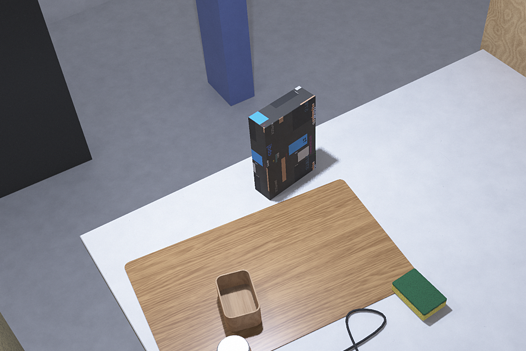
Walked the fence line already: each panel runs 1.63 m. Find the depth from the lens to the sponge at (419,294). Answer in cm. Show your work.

True span ≈ 7.2 cm
Opposite edges: (407, 305), (430, 282)
Span in the image = √((430 − 407)² + (305 − 282)²) = 33 px
Focal length ≈ 660 px
Distance = focal length × true span / span in the image = 660 × 7.2 / 33 = 144.0 cm
